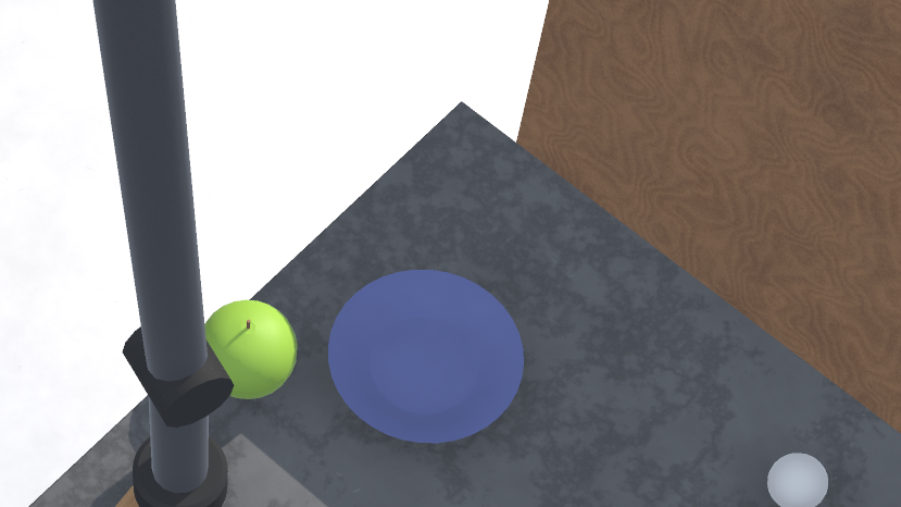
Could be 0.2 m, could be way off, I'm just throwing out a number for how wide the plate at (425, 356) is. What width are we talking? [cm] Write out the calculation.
Distance ≈ 166.3 cm
Endpoints: (328, 356), (523, 356)
Apparent size = 523 - 328 = 195 px
Focal length ≈ 2220 px
True size = distance · apparent size / focal length = 166.3 · 195 / 2220 = 14.6 cm
